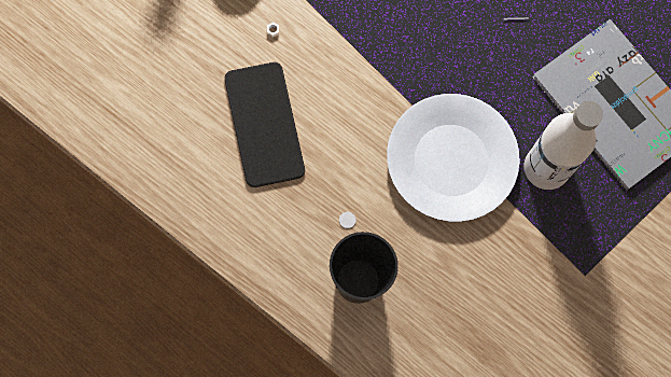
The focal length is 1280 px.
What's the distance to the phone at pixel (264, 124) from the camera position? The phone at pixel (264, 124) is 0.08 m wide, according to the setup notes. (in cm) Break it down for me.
Real size ~ 8.0 cm (as stated)
Edge pixels: (235, 130), (293, 118)
Apparent size = sqrt((293 - 235)**2 + (130 - 118)**2) = 59 px
Distance from the camera = focal length * real size / apparent size = 1280 * 8.0 / 59 = 173.6 cm
